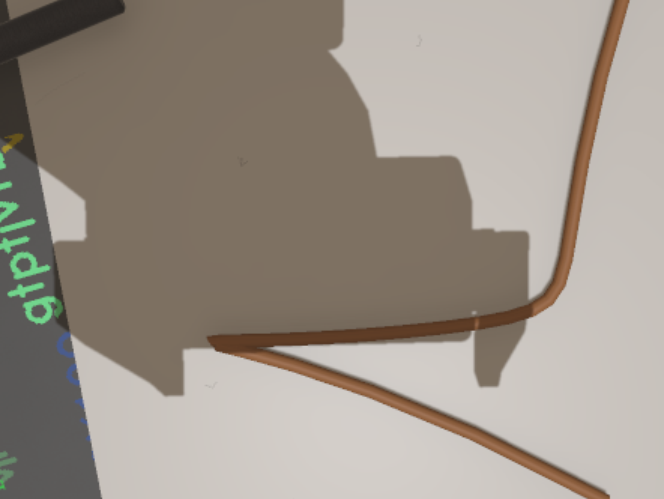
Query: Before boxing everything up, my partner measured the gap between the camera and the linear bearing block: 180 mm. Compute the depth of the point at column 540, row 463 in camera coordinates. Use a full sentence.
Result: Seen from the camera, the point at column 540, row 463 lies at a depth of 204 mm.
